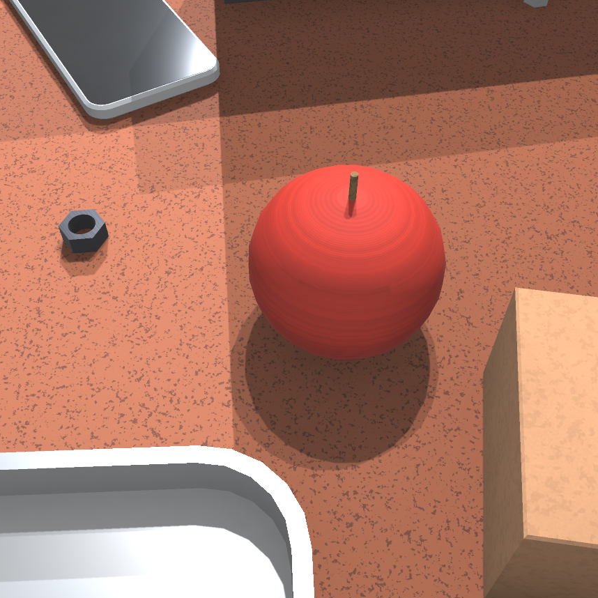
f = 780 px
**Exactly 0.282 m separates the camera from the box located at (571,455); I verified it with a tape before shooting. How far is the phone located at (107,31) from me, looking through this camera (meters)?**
Approx. 0.542 meters.

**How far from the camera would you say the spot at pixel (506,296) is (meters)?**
Approx. 0.417 meters.

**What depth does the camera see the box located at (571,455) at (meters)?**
0.282 meters.

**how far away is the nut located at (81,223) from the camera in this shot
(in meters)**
Approx. 0.439 meters.

